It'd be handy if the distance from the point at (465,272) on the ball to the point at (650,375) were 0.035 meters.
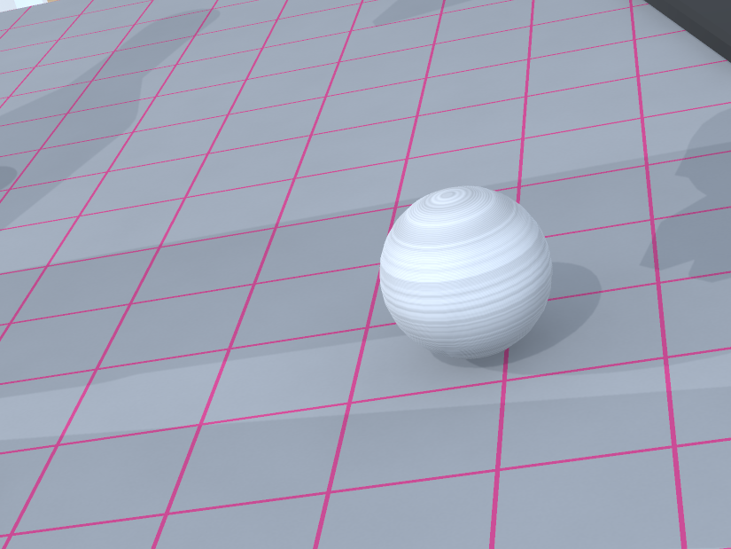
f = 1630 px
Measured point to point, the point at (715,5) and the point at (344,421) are 0.238 meters apart.
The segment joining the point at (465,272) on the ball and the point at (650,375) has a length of 0.046 meters.
